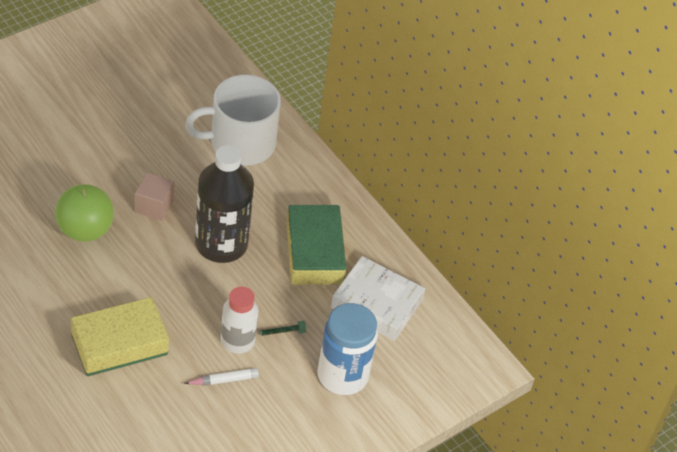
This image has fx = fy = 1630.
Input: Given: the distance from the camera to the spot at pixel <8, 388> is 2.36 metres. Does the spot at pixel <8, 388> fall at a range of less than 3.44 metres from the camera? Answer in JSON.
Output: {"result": true}
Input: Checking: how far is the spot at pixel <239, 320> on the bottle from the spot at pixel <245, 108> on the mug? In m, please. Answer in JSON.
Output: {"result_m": 0.48}
